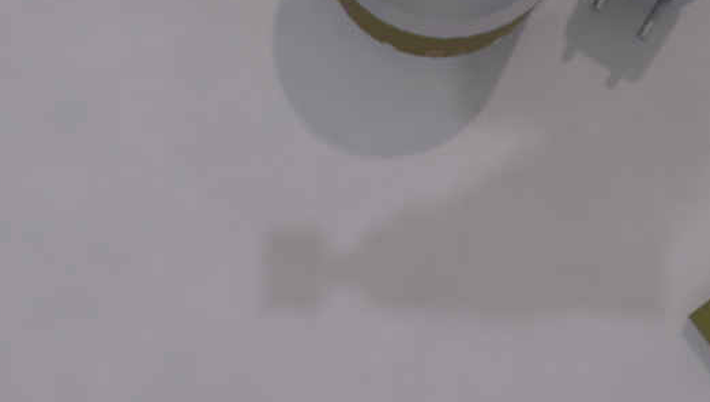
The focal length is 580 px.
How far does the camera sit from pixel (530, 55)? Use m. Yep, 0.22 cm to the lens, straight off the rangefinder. About 0.22m, going by the photo. Is 0.22 cm a typo?
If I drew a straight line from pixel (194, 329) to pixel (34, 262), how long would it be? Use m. Around 0.066m.
